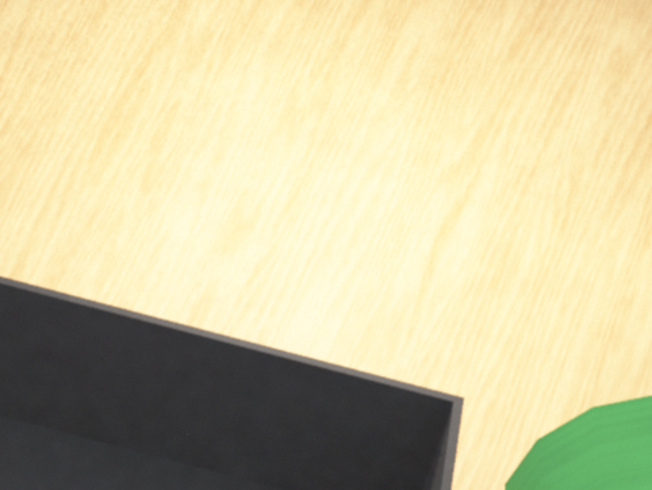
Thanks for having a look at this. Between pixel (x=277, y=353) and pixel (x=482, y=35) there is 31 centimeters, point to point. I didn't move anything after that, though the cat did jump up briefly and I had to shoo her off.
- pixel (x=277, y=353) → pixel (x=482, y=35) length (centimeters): 31
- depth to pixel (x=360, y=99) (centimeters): 170.7
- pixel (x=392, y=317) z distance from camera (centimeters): 161.2
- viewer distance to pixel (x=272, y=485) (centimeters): 152.3
